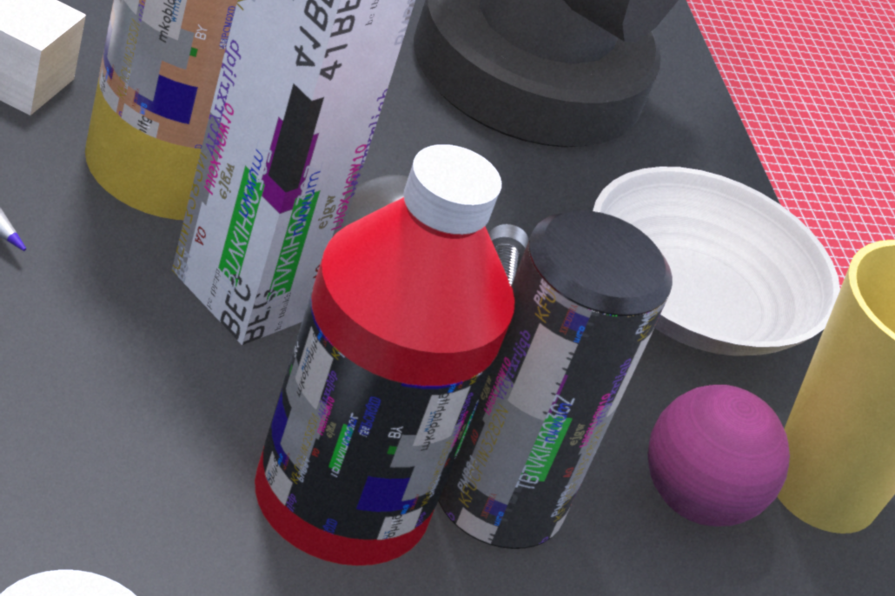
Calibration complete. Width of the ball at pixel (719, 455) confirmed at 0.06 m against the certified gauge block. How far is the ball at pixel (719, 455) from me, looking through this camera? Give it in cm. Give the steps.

Real span = 6.0 cm (as stated)
Opposite edges: (668, 405), (768, 505)
Span in pixels = sqrt((768 - 668)**2 + (505 - 405)**2) = 141 px
Focal length ~ 1950 px
Distance from the camera = focal length * real span / span in pixels = 1950 * 6.0 / 141 = 83.0 cm
